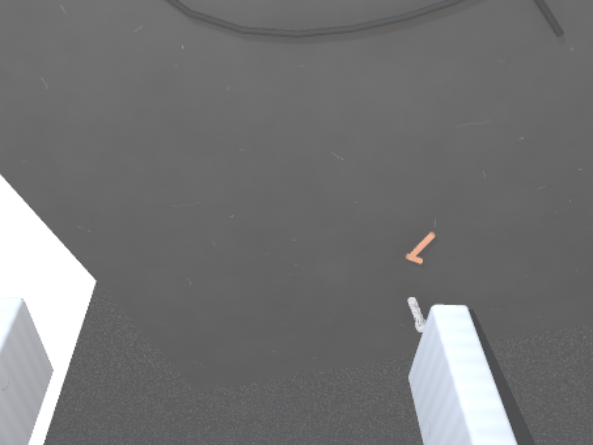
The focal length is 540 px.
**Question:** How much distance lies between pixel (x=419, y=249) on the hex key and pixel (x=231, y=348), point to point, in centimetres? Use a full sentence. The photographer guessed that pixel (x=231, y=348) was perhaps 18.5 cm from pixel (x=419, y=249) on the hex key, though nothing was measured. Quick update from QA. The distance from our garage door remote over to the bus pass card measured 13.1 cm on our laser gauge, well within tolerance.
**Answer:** The vector from pixel (x=419, y=249) on the hex key to pixel (x=231, y=348) has a length of 23.4 cm.

